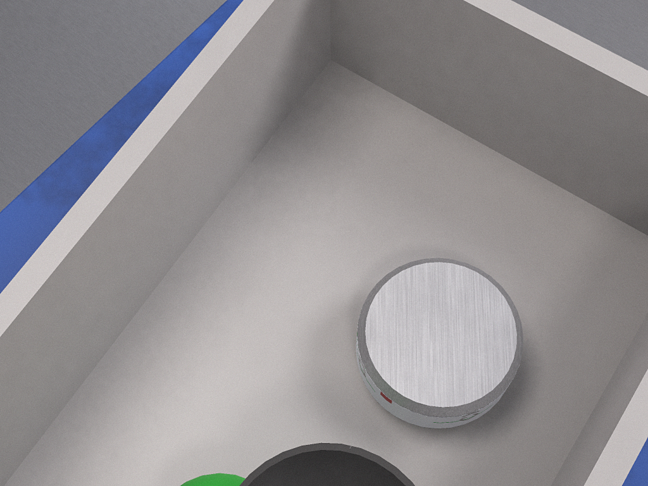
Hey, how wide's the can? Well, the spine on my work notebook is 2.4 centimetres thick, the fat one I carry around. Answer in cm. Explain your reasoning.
Depth ≈ 50.6 cm
Endpoints: (368, 296), (506, 388)
Apparent size = √((506 − 368)² + (388 − 296)²) = 166 px
Focal length ≈ 1000 px
Actual size = depth × apparent size ÷ focal length = 50.6 × 166 ÷ 1000 = 8.4 cm
